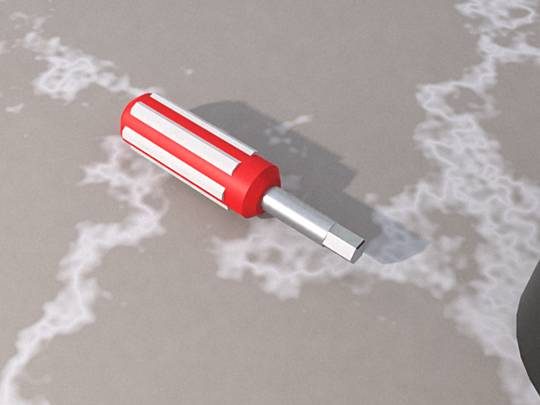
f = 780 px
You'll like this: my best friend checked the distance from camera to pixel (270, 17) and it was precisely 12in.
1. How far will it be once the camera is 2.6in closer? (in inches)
9.4in
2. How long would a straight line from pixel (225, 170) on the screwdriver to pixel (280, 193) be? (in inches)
0.7in
